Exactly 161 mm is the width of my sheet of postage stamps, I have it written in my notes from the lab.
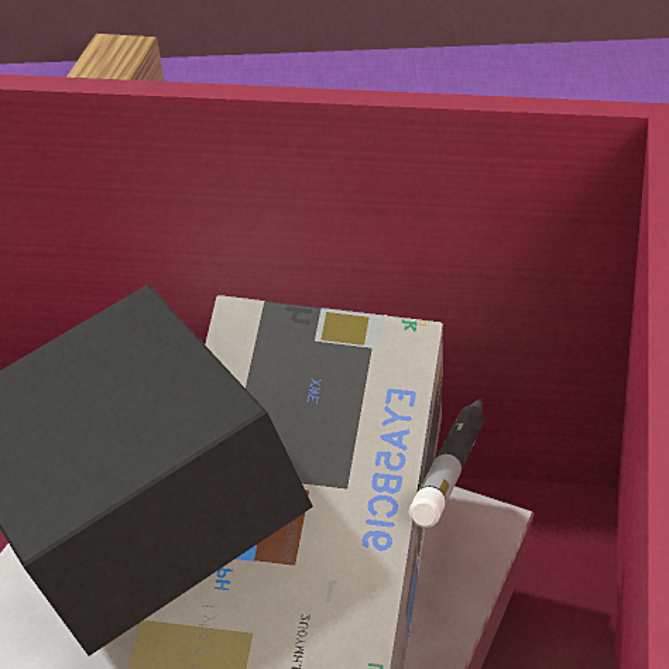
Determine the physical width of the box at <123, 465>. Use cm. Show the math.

Depth: about 36.0 cm
Edges: (5, 537), (239, 381)
Size in the image = sqrt((239 - 5)^2 + (537 - 381)^2) = 281 px
Focal length: about 1420 px
Real size = depth * size in the image / focal length = 36.0 * 281 / 1420 = 7.1 cm
